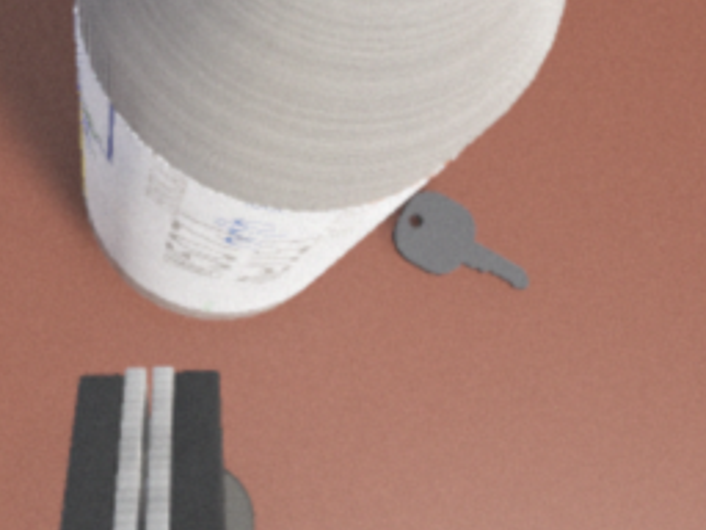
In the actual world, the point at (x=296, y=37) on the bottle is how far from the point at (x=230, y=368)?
It's about 16.6 cm.

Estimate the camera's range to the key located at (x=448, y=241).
30 cm or so.

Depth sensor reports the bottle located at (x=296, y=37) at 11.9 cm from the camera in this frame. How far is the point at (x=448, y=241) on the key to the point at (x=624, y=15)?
8.1 cm

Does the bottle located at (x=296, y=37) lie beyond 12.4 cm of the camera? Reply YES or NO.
NO

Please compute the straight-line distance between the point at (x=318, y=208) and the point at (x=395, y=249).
Straight line: 12.5 cm.

